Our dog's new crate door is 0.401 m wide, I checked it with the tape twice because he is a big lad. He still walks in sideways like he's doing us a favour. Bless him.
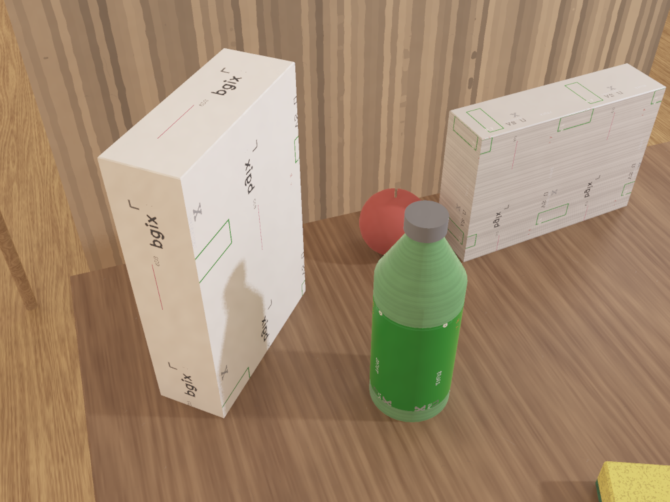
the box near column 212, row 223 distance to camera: 0.491 m
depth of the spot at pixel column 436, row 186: 1.224 m
